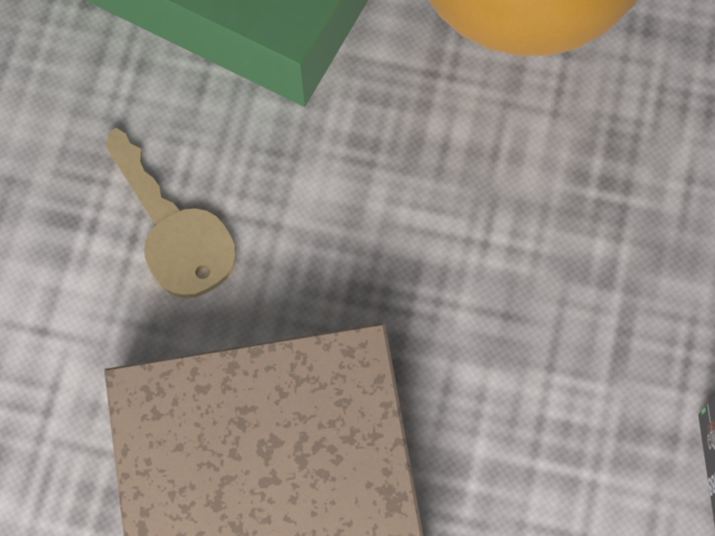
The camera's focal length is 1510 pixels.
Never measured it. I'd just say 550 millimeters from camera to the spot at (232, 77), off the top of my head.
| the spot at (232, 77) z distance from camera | 427 millimeters |
